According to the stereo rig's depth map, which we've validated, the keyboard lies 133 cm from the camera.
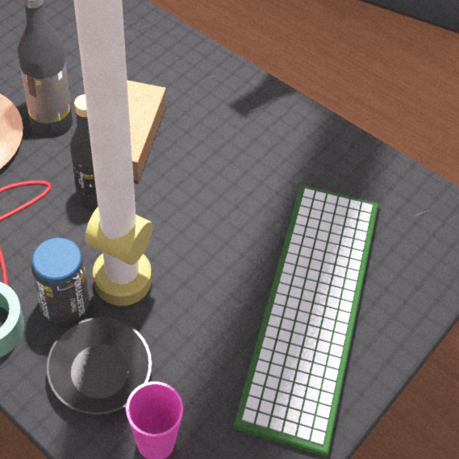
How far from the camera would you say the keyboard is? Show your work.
Depth = 133.0 cm (given)
So the depth is 133.0 cm.
